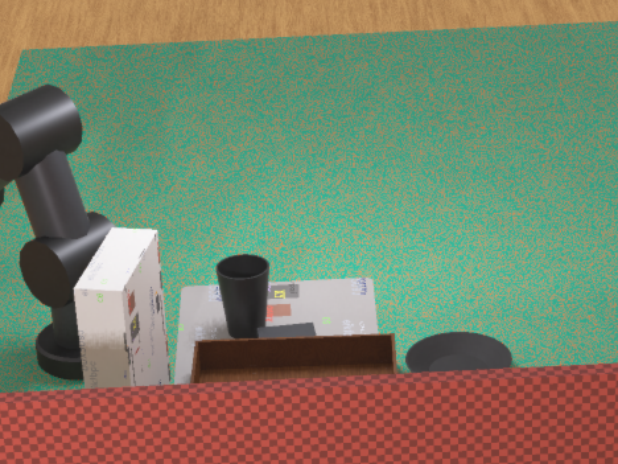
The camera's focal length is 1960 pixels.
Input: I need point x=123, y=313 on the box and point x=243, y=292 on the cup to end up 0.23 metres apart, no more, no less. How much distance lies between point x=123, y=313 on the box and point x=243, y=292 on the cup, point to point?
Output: 0.31 metres
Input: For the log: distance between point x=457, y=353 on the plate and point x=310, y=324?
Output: 0.21 metres
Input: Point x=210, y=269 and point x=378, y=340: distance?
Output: 0.39 metres
